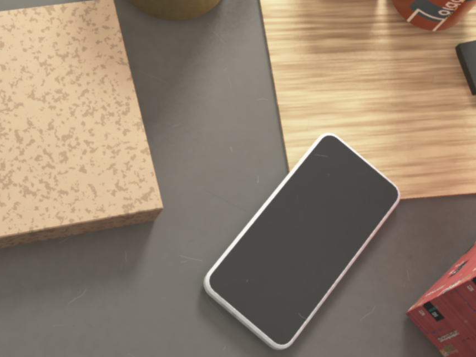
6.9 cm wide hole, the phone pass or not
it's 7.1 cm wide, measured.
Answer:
no
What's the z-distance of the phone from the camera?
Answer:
~81 cm
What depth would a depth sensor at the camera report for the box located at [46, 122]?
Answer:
~77.6 cm
